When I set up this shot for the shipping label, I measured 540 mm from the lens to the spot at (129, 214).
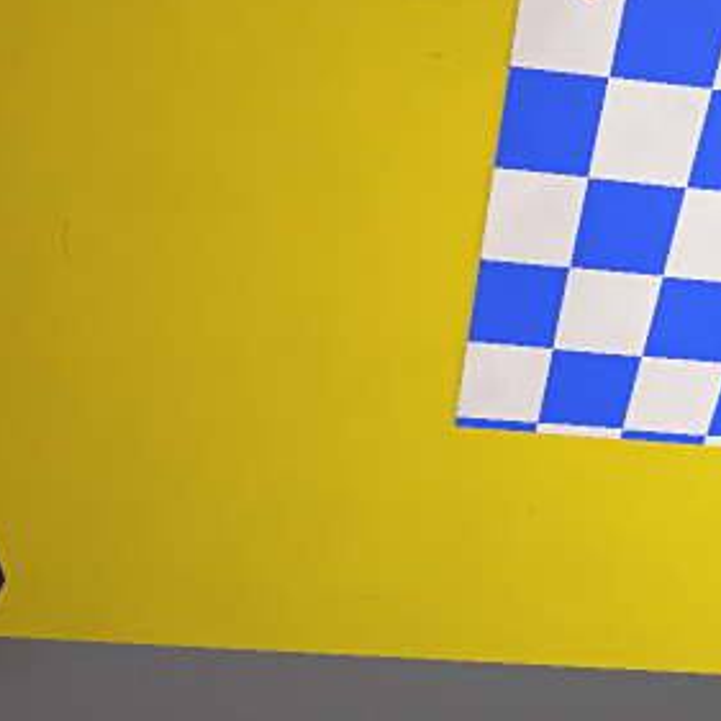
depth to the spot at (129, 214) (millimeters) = 540
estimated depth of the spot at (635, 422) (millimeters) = 600
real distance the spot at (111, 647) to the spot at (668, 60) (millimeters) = 1743
